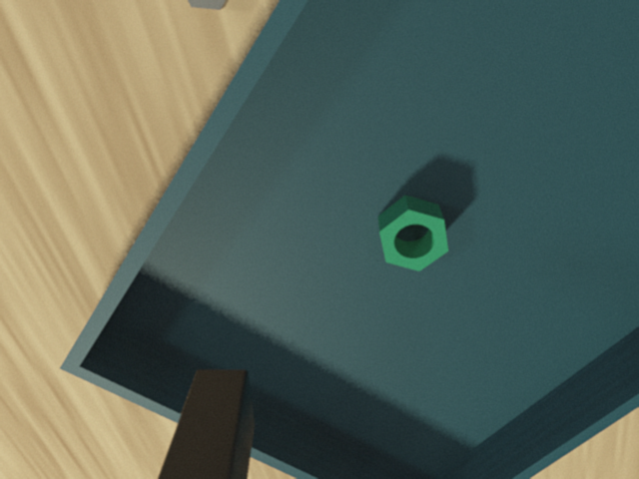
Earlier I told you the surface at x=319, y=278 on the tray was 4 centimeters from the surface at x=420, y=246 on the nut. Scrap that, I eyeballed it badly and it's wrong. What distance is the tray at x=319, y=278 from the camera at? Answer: 17.9 centimeters
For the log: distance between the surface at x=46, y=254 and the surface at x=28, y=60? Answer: 6.7 centimeters
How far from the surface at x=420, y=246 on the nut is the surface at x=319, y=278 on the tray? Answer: 3.7 centimeters
